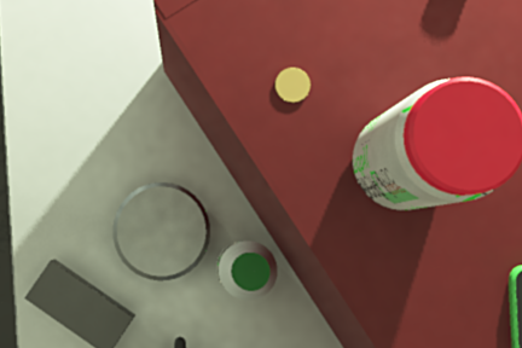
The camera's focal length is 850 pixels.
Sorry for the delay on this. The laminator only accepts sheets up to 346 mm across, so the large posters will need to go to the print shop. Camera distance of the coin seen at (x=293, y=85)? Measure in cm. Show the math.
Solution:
Actual size ≈ 2.2 cm
Endpoints: (280, 73), (304, 96)
Size in pixels = sqrt((304 - 280)^2 + (96 - 73)^2) = 33 px
Distance from the camera = focal length * actual size / size in pixels = 850 * 2.2 / 33 = 56.7 cm
